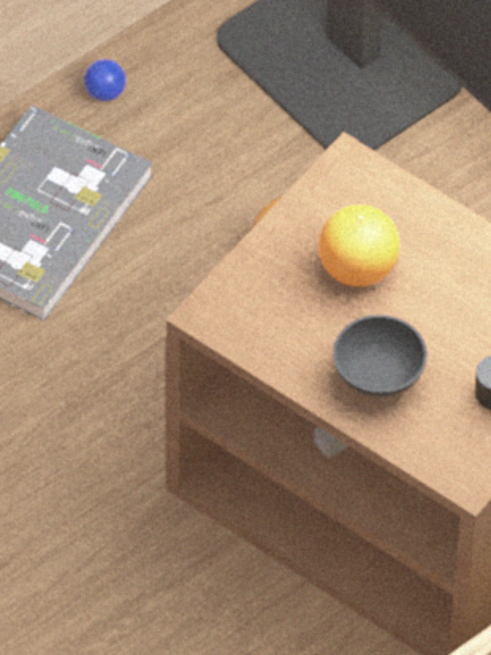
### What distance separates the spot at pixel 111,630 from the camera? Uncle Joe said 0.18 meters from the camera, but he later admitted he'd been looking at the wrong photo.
Estimated at 4.97 meters.

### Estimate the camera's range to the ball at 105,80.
It's 5.3 meters away.

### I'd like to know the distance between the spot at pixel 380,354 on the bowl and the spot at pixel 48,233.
Estimated: 0.52 meters.

